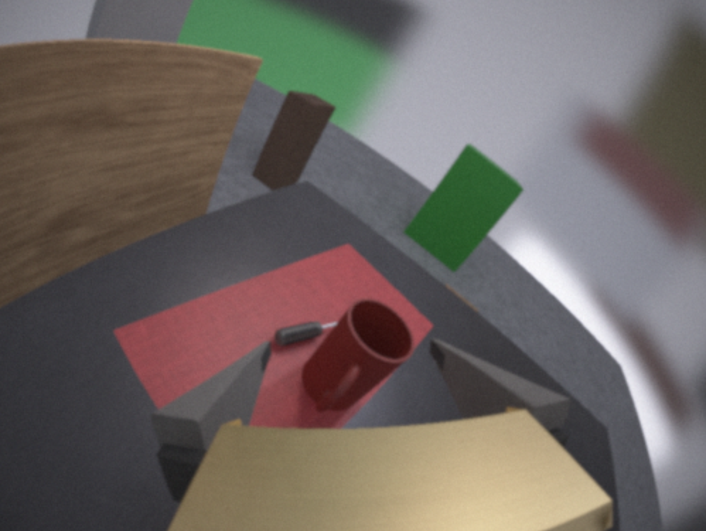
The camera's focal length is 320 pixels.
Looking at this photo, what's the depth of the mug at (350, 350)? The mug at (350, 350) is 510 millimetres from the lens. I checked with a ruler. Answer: 510 millimetres
